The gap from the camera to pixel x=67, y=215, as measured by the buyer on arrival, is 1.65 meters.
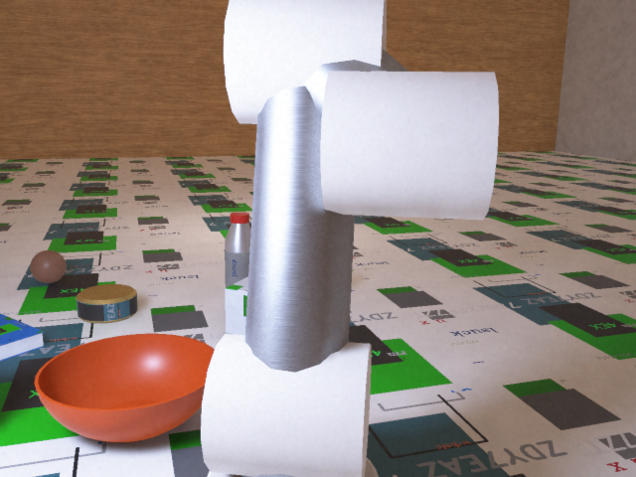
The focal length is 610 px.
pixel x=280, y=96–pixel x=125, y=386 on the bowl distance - 0.39 meters
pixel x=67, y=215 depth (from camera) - 1.65 meters
